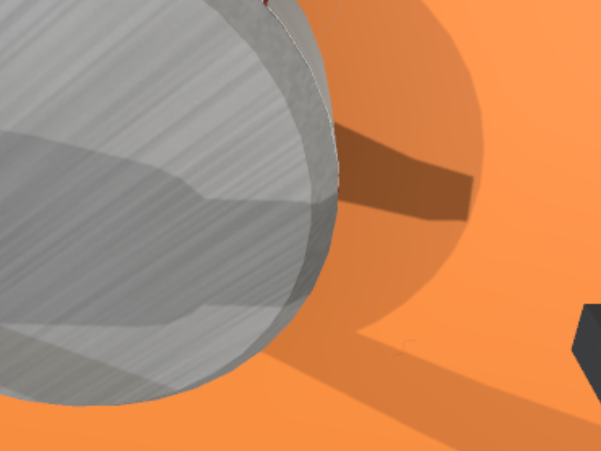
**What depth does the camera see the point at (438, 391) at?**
Estimated at 0.17 metres.

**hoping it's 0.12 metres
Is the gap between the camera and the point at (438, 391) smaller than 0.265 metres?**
Yes

